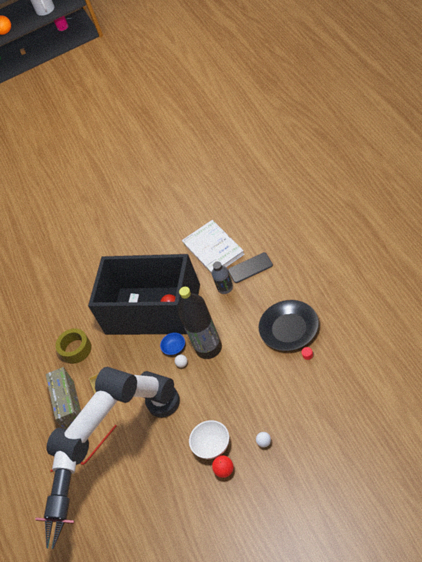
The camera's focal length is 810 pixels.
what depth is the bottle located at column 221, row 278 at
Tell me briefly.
About 8.7 ft from the camera.
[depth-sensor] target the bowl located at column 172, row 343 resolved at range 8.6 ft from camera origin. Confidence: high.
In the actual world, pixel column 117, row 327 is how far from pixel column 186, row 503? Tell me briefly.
2.1 ft
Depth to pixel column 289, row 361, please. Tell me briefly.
8.2 ft.
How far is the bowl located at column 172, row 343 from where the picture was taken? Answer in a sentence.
It's 8.6 ft.
